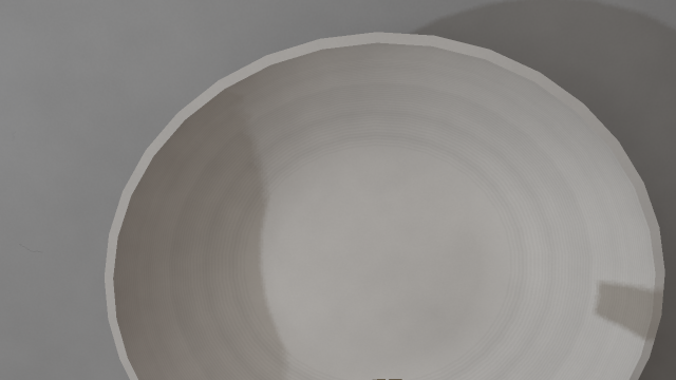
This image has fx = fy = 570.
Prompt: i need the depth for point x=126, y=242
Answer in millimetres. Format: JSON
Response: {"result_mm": 190}

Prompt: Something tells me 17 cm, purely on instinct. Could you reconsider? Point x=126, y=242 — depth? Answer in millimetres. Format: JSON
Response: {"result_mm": 190}

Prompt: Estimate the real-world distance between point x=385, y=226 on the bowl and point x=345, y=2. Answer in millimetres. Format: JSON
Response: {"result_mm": 83}

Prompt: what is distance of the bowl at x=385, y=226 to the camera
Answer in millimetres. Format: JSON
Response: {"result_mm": 216}

